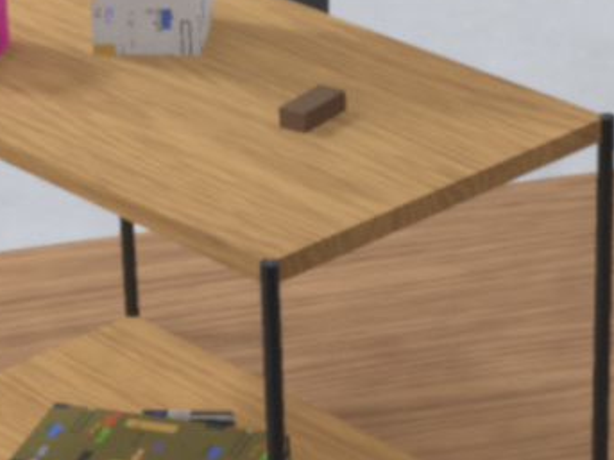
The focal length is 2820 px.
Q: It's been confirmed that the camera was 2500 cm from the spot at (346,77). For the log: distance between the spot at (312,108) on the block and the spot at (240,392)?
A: about 40 cm
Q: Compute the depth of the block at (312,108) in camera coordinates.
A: about 170 cm
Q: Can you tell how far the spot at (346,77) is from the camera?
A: That 2500 cm doesn't fit this picture. I'd estimate 178 cm.
